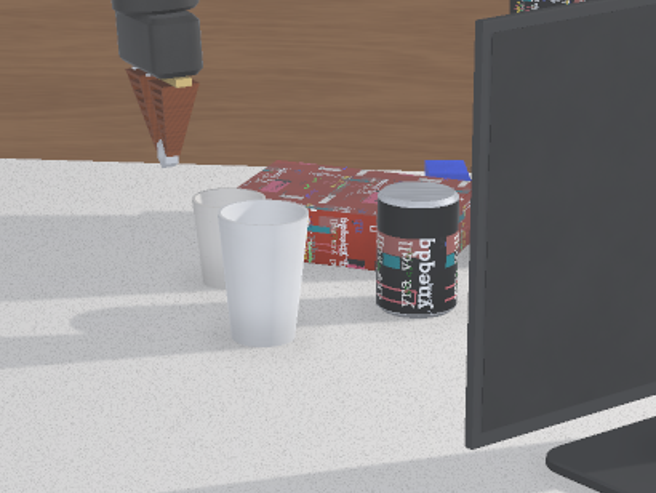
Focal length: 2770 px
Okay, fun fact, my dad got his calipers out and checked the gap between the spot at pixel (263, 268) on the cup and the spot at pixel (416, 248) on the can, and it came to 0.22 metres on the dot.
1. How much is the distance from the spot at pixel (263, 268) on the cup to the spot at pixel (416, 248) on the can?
Based on your figure, 0.22 metres.
